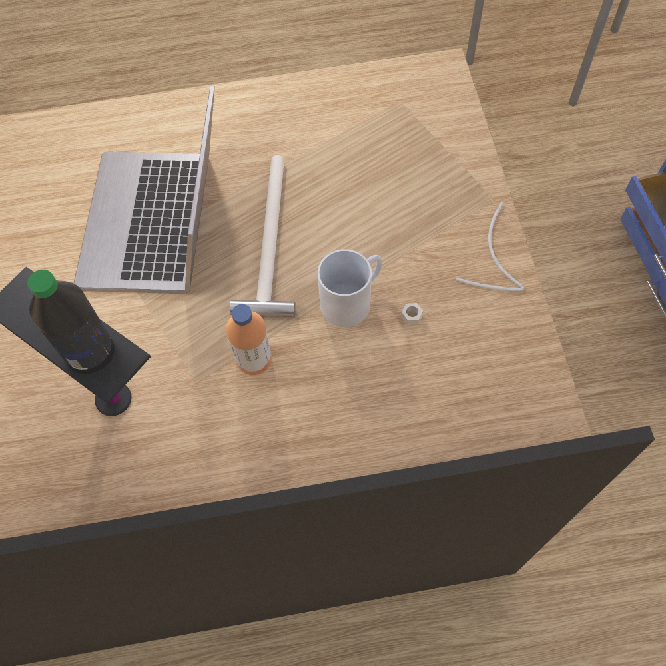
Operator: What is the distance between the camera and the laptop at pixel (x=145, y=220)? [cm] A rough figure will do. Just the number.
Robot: 146
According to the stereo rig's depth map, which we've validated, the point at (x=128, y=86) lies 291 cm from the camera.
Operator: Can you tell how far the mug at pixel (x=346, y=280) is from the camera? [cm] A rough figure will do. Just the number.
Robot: 148
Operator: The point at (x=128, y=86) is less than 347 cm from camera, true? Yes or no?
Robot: yes
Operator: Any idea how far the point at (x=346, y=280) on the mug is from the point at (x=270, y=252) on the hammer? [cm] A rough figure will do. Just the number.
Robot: 15
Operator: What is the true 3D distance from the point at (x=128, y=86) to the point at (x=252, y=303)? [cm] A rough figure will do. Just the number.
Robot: 179
